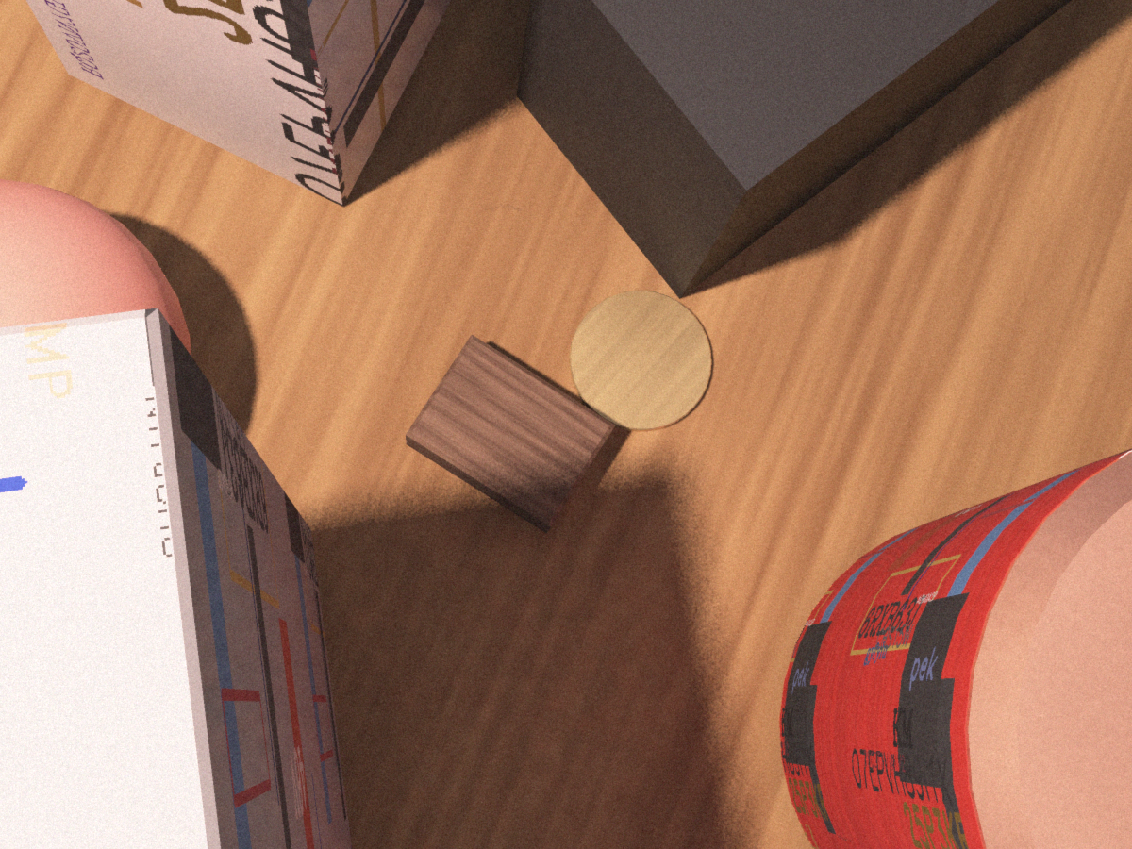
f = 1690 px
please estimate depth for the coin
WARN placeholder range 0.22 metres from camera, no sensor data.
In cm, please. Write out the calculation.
Real size ≈ 2.5 cm
Edges: (582, 319), (699, 400)
Size in the image = √((699 - 582)² + (400 - 319)²) = 142 px
Distance = focal length · real size / size in the image = 1690 · 2.5 / 142 = 29.8 cm
